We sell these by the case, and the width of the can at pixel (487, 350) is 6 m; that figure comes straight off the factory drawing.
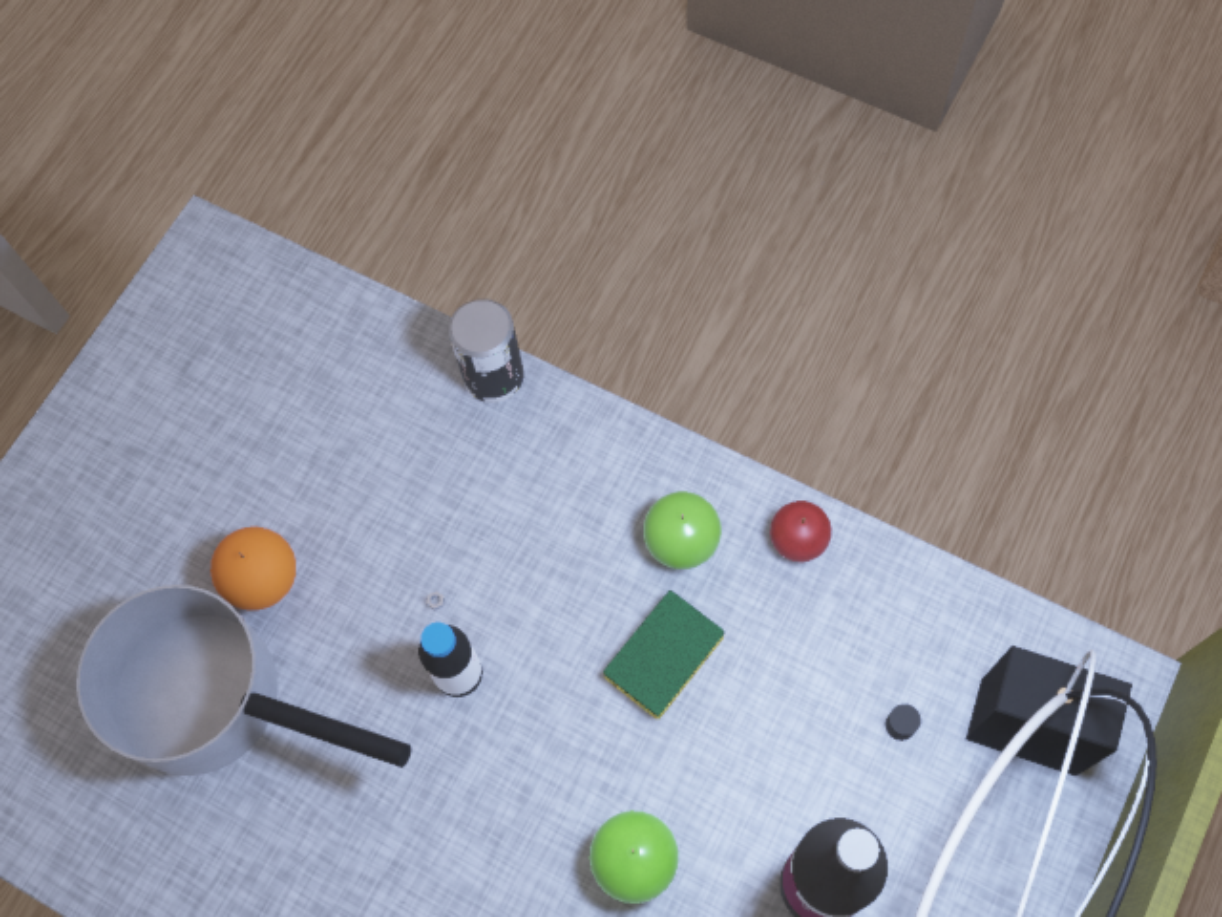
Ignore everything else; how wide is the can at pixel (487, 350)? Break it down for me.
6 m can't be right, so I'll go by the picture.
Distance ≈ 145.7 cm
Edges: (458, 357), (515, 344)
Apparent size = √((515 - 458)² + (357 - 344)²) = 58 px
Focal length ≈ 1450 px
Real size = distance · apparent size / focal length = 145.7 · 58 / 1450 = 5.8 cm
